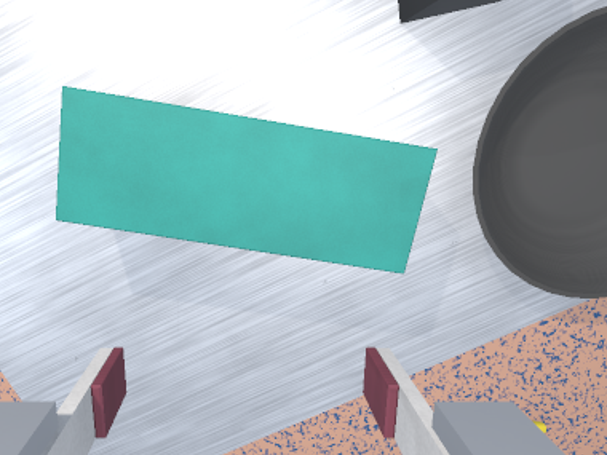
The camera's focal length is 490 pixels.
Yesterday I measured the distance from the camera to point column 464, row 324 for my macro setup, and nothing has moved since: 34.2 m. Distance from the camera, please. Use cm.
Roughly 34.2 cm. The 34.2 m figure must have the wrong number or unit.

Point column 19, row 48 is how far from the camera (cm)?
27.1 cm

